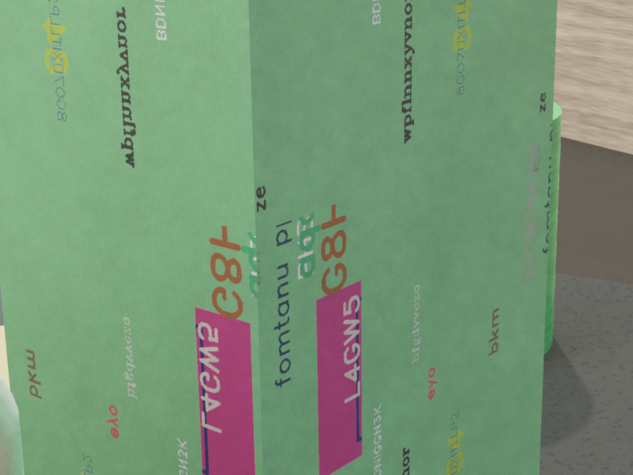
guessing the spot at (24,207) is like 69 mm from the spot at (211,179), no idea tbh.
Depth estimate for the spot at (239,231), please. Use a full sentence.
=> The spot at (239,231) sits 214 mm from the camera.
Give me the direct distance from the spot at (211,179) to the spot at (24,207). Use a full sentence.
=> As the crow flies, the spot at (211,179) to the spot at (24,207) is 49 mm.
